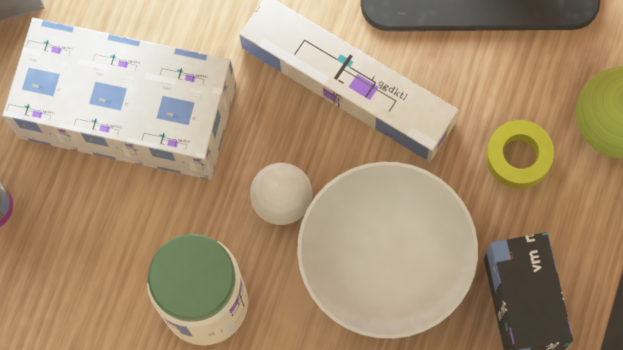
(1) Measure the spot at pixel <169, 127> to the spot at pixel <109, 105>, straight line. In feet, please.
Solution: My estimate is 0.2 feet.
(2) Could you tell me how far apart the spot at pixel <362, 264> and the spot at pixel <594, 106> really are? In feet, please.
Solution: ~0.8 feet
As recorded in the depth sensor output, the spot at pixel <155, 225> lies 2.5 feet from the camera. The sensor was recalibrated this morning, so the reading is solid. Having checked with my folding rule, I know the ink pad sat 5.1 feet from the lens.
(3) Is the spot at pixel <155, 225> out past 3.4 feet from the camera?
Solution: no
